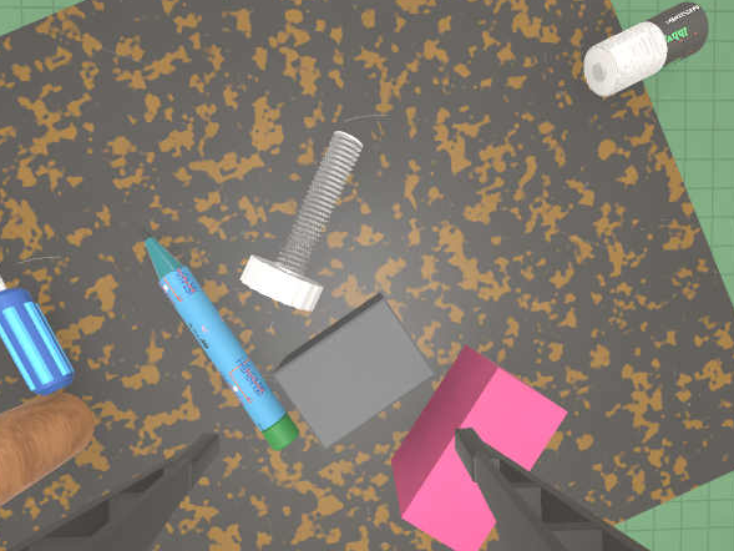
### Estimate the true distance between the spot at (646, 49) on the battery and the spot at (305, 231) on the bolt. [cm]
~18.6 cm

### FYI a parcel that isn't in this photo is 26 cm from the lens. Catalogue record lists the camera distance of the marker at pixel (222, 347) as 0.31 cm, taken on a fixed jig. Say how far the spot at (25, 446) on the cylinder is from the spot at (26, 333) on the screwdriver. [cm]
~5.6 cm

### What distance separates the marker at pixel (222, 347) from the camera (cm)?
About 21.7 cm, going by the photo. Is 0.31 cm a typo?

